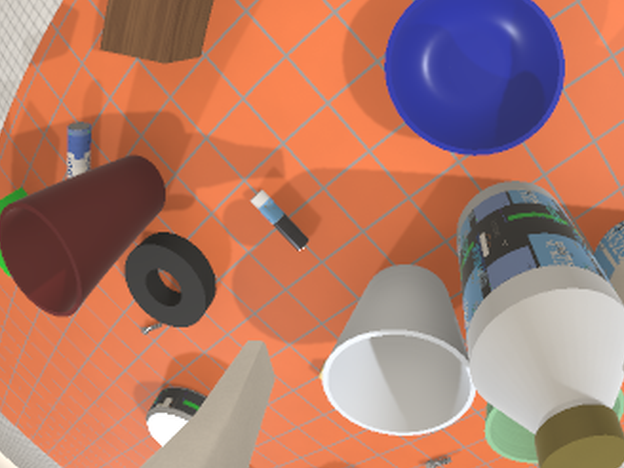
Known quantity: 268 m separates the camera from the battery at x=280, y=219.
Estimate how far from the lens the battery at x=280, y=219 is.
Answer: I think there's been a mix-up: it looks like 268 millimeters, not 268 m.
